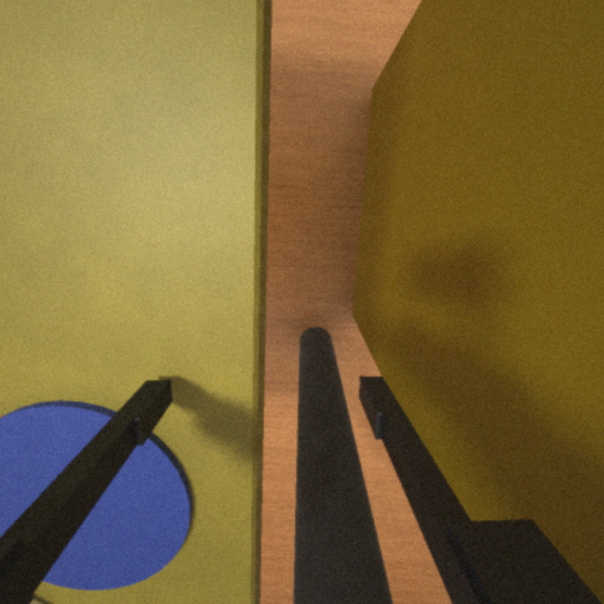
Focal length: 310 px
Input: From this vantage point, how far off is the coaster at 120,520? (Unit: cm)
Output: ~14.9 cm
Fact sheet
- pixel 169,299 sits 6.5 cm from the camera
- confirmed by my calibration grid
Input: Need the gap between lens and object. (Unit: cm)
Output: 6.5 cm
